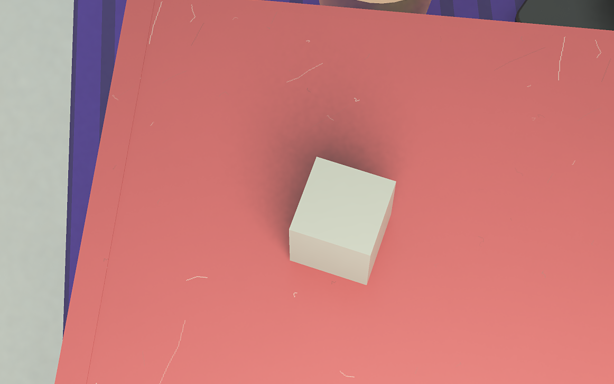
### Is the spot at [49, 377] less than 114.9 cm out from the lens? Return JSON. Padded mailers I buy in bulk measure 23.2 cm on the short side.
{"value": false}

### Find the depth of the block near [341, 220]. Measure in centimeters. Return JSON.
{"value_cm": 37}

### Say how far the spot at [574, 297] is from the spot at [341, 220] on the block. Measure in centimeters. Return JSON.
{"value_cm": 7.8}

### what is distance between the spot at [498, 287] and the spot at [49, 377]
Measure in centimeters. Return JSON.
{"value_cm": 132.4}

